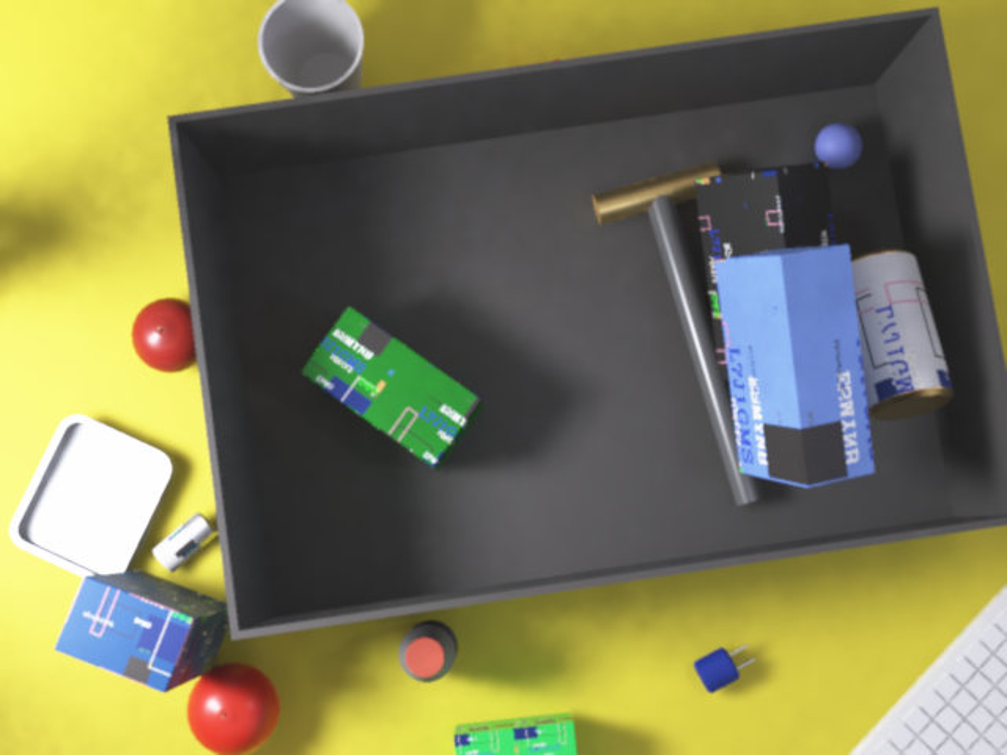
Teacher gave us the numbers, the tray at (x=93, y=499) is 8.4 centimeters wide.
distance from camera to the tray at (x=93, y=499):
93.2 centimeters
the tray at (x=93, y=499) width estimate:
8.4 centimeters
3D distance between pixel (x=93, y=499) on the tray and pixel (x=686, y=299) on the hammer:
41.6 centimeters
